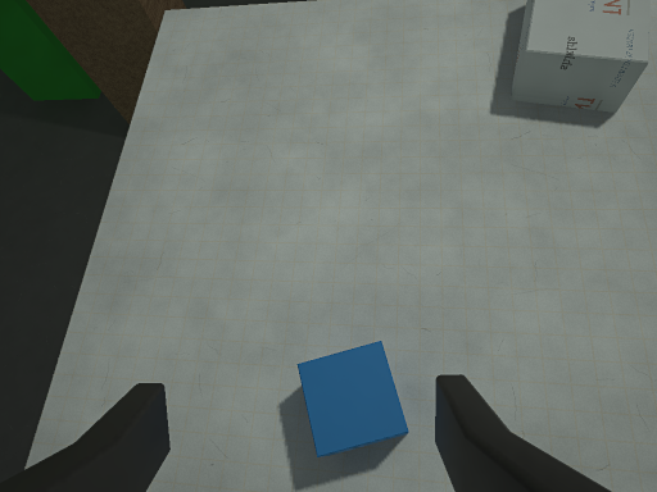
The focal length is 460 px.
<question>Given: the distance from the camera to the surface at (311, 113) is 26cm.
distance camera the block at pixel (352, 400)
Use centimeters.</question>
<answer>~16cm.</answer>
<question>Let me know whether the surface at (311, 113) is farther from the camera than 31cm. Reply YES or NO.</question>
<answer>NO.</answer>
